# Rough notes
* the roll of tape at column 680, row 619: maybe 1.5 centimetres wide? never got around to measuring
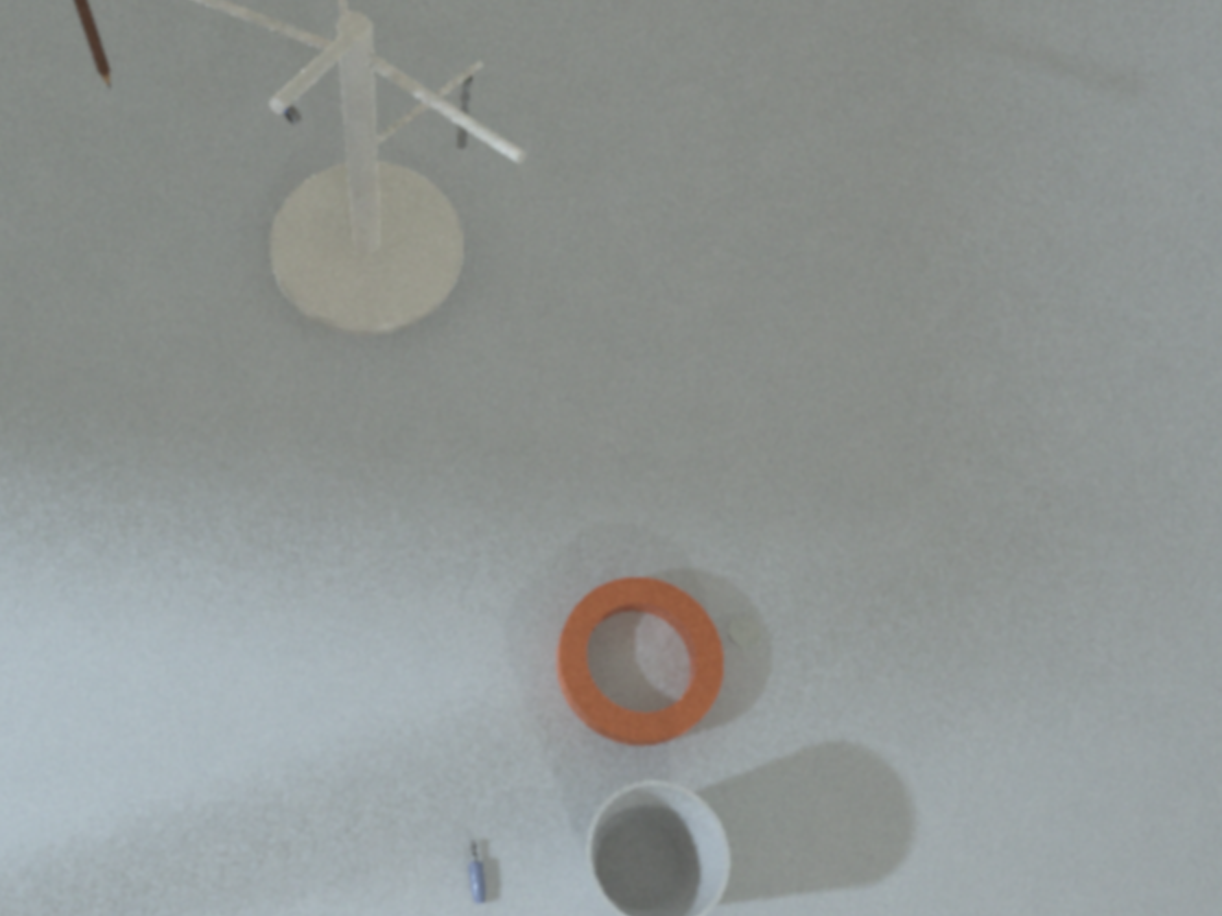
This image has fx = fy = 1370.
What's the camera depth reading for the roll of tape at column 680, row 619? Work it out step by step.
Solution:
Physical size ≈ 11.4 cm
Opposite edges: (556, 661), (722, 661)
Size in pixels = 722 − 556 = 166 px
Distance from the camera = focal length × physical size ÷ size in pixels = 1370 × 11.4 ÷ 166 = 94.1 cm
